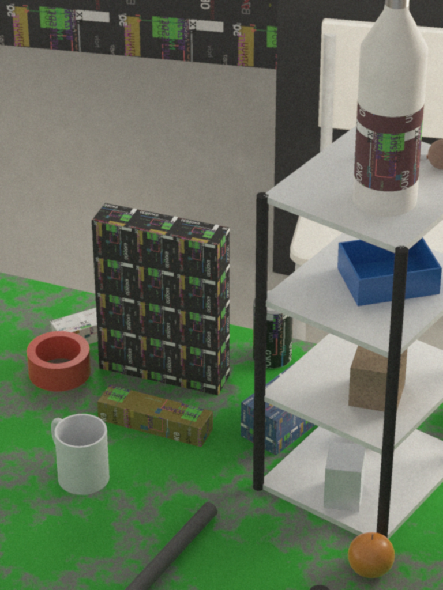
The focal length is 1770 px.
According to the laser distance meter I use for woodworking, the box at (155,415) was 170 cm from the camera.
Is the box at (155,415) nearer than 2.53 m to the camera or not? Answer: Yep
